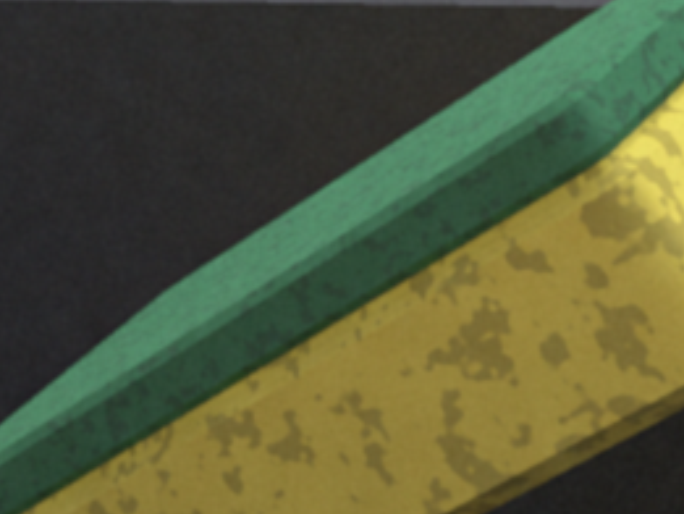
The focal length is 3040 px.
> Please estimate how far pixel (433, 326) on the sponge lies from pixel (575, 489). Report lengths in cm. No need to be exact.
12cm
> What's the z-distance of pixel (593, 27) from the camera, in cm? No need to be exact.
28cm
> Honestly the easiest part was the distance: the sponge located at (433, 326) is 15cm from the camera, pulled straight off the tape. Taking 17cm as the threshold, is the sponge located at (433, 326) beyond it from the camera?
No
